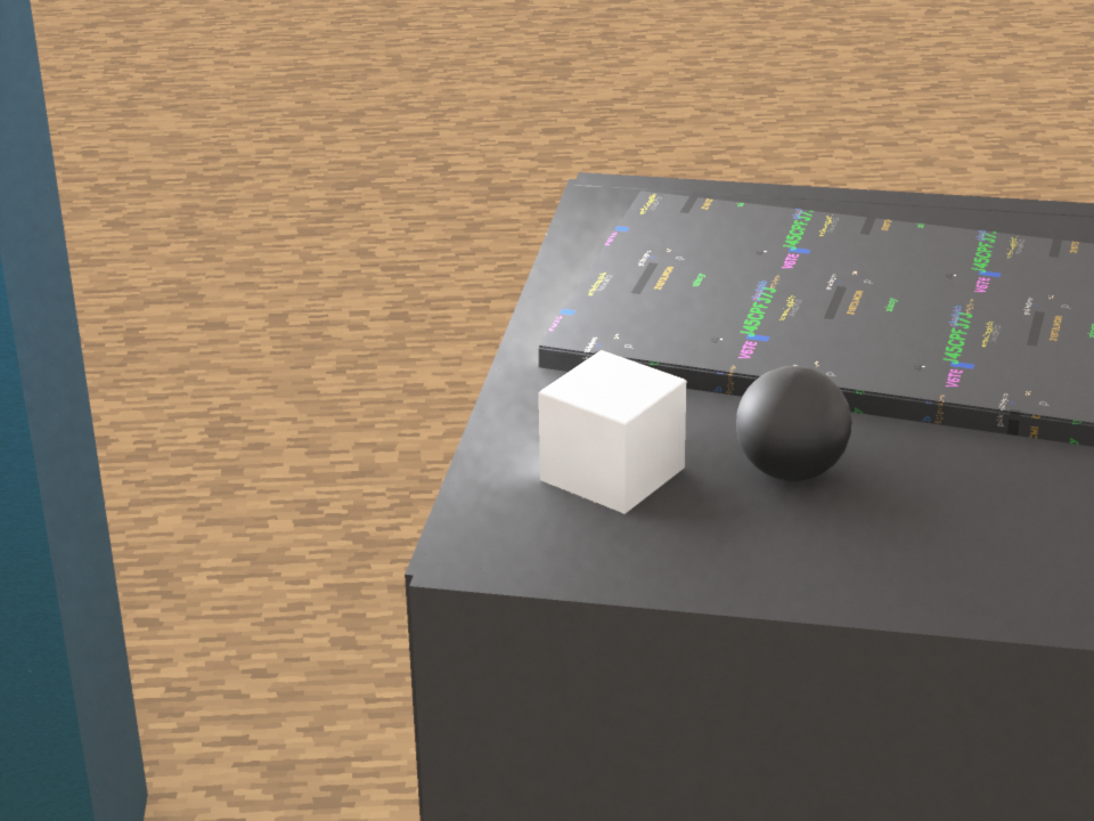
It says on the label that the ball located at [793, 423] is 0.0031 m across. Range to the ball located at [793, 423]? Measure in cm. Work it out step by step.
0.0031 m can't be right, so I'll go by the picture.
Real size ≈ 4.2 cm
Endpoints: (736, 423), (850, 423)
Size in the image = 850 − 736 = 114 px
Focal length ≈ 2100 px
Distance = focal length × real size ÷ size in the image = 2100 × 4.2 ÷ 114 = 77.4 cm
